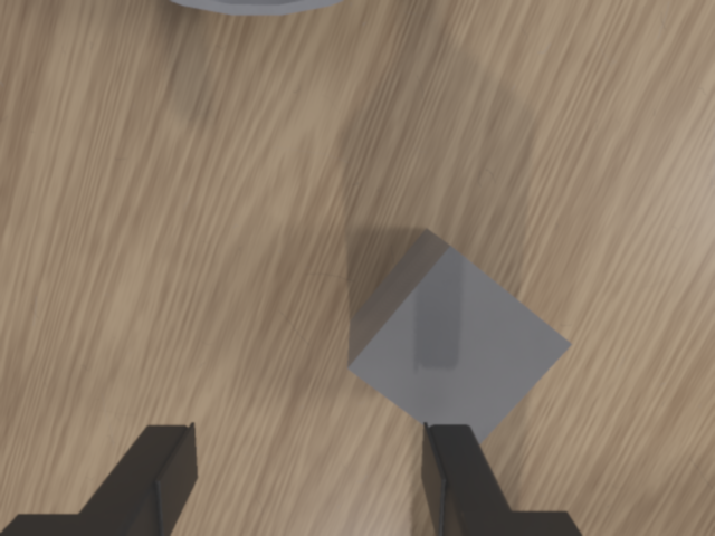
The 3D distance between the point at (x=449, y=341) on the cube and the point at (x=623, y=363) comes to 0.109 m.
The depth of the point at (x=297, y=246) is 0.207 m.
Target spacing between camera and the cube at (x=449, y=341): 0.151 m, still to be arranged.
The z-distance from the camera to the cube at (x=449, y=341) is 0.159 m.
